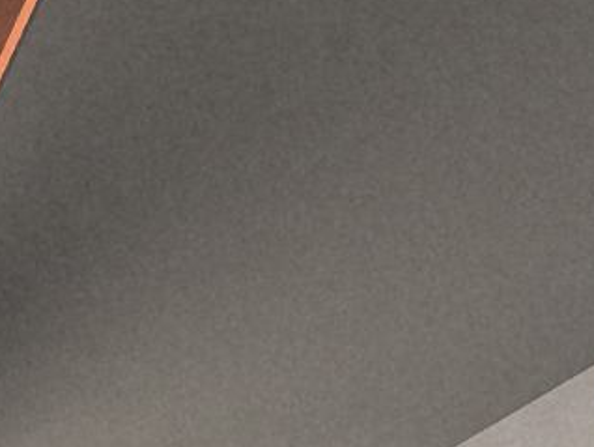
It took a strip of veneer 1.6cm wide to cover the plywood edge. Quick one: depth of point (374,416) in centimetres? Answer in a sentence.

The distance from the camera to point (374,416) is 30.5 cm.

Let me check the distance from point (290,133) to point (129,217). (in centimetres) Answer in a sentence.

A string stretched from point (290,133) to point (129,217) would measure 6.4 cm.

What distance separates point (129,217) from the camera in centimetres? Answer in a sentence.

The scene depth at point (129,217) is 28.8 cm.

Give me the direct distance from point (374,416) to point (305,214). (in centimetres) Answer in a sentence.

Measured in 3D, the distance from point (374,416) to point (305,214) is 8.4 cm.

